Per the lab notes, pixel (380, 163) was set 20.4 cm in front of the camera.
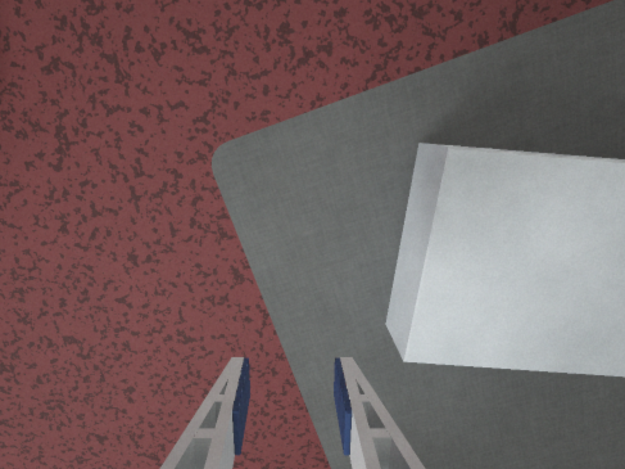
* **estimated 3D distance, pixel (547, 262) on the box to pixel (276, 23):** 16.5 cm
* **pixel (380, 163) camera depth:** 20.4 cm
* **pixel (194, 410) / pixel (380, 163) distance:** 19.2 cm
